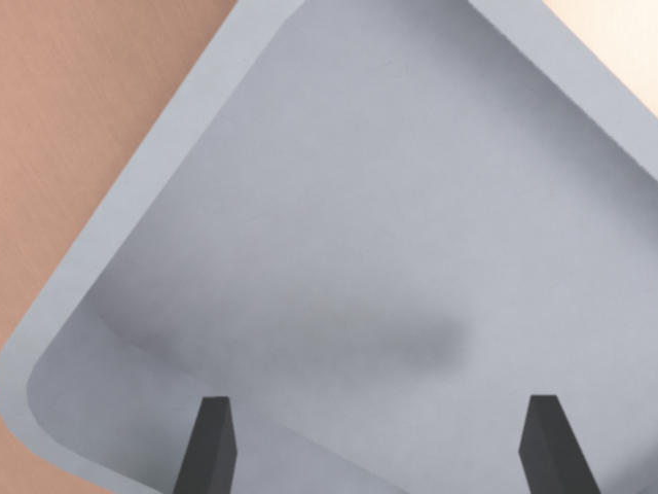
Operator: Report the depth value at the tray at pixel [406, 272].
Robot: roughly 0.167 metres
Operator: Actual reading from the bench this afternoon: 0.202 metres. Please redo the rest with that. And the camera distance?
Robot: 0.202 metres
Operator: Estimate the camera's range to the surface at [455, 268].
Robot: roughly 0.201 metres
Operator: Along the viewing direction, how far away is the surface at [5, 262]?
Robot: roughly 0.205 metres
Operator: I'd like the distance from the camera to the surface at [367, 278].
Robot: roughly 0.203 metres
